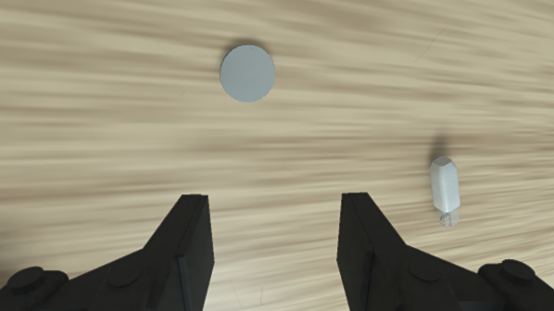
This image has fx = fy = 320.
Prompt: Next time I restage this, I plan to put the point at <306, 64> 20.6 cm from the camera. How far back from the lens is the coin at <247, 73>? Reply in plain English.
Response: The camera is 13.9 cm from the coin at <247, 73>.

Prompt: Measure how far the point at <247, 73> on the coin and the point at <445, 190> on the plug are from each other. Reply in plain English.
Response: My estimate is 14.3 cm.

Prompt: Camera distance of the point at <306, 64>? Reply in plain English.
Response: That's 14.9 cm.

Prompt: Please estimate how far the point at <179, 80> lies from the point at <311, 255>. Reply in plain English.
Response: ~12.6 cm

